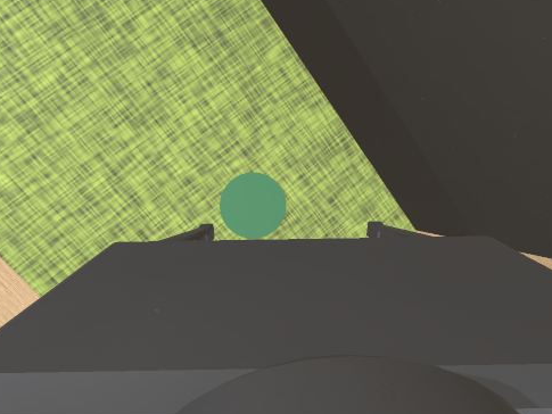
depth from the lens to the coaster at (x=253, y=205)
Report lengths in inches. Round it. approximately 15 in
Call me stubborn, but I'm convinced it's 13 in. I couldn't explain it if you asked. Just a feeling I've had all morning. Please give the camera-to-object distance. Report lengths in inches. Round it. approximately 15 in
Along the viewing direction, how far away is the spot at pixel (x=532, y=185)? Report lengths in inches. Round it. approximately 22 in
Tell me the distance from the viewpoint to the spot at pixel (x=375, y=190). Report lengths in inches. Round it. approximately 17 in
